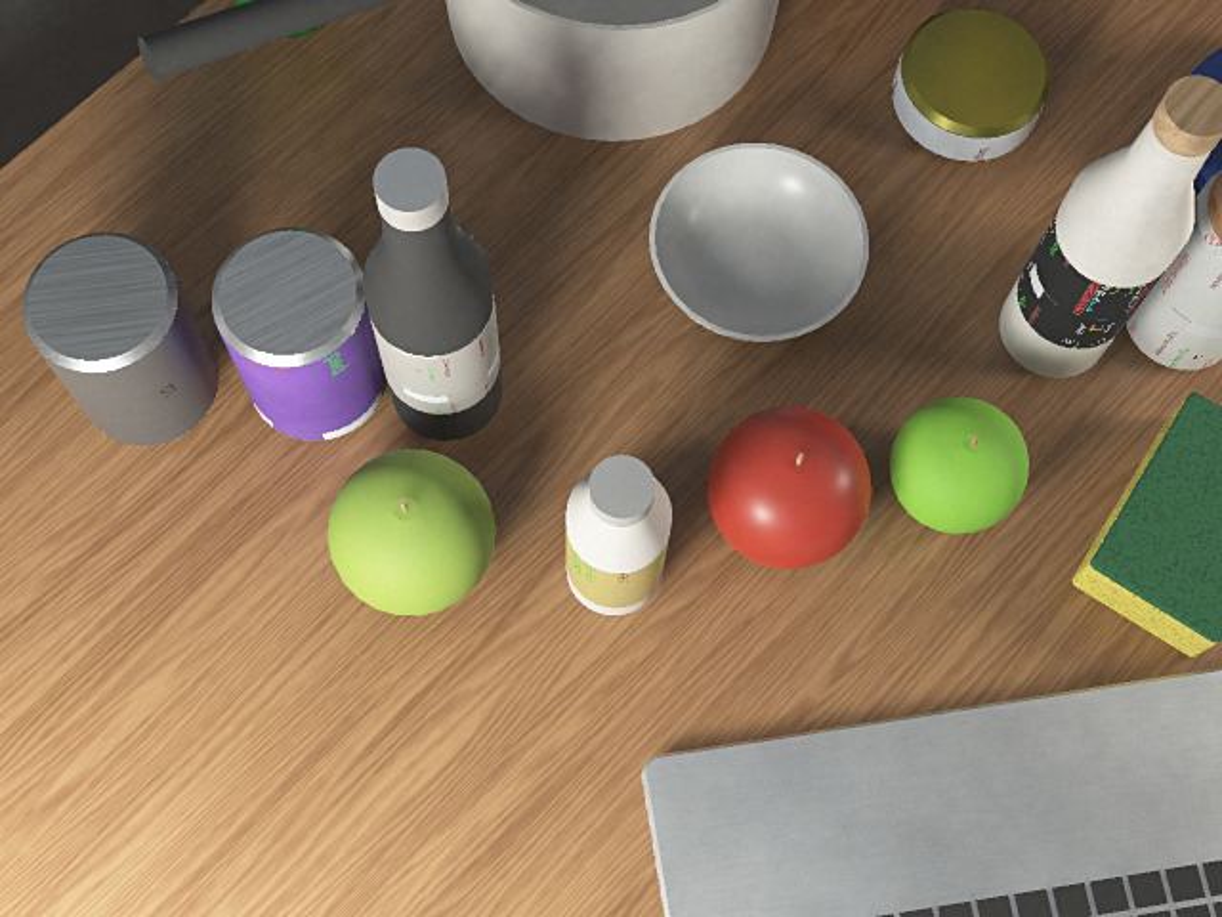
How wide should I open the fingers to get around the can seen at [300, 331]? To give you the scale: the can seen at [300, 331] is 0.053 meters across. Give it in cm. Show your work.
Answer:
Real size = 5.3 cm (given)
So the width is 5.3 cm.
